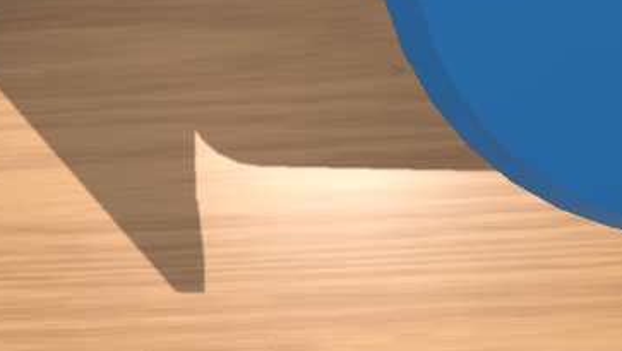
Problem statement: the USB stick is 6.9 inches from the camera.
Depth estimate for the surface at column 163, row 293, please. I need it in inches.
6.3

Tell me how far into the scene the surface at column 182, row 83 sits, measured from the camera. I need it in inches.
5.5

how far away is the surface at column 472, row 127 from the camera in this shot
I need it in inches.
4

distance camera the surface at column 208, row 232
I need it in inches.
6

